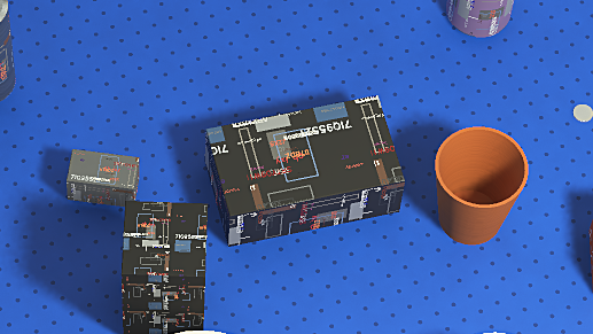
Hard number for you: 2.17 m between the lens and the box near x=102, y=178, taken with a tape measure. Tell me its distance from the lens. 2.17 m
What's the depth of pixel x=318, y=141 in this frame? 2.17 m
